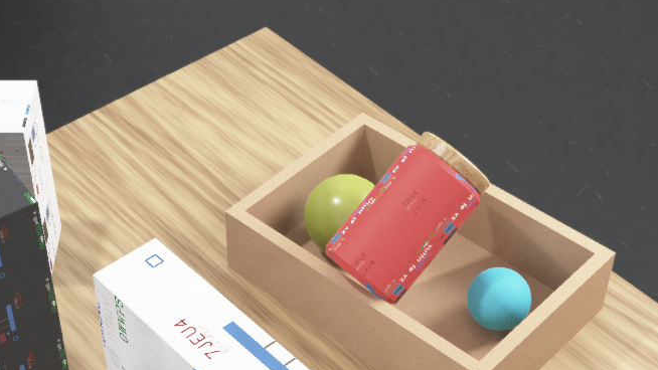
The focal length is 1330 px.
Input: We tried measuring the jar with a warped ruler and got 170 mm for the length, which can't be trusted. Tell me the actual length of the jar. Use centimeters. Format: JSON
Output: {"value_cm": 14.1}
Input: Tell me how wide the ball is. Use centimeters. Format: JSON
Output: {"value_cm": 5.7}
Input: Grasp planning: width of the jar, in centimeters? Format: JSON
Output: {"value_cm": 8}
